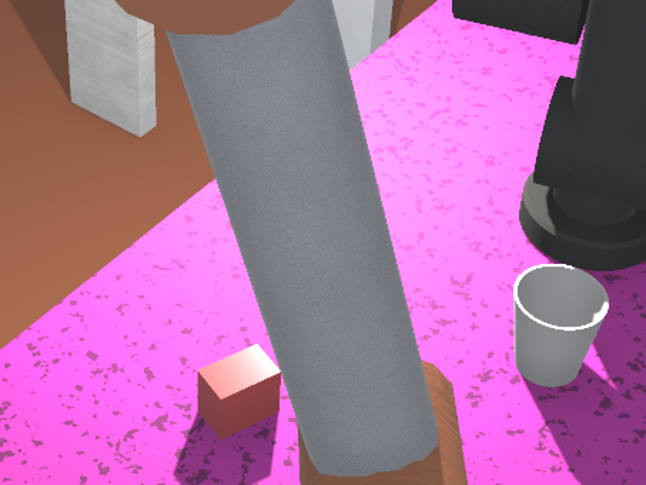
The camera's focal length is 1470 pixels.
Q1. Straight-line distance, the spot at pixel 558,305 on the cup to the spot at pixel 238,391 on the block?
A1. about 11.7 inches

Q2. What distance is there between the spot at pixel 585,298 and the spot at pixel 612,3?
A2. about 9.9 inches

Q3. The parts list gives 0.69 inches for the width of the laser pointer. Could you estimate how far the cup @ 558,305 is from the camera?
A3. about 50.8 inches

